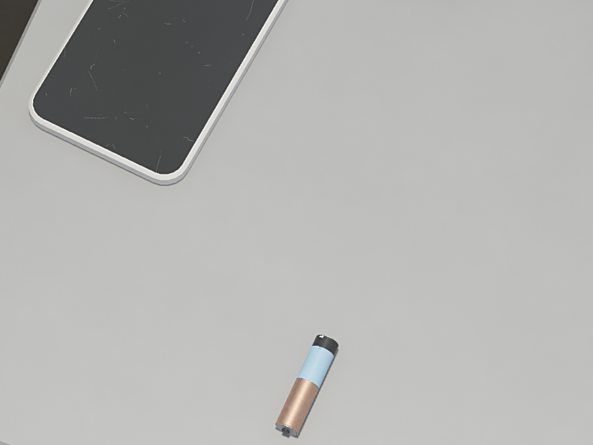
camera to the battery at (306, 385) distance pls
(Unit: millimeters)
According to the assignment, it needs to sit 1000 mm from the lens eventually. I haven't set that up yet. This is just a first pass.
1145 mm
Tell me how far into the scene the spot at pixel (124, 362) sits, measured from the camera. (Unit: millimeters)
1159 mm
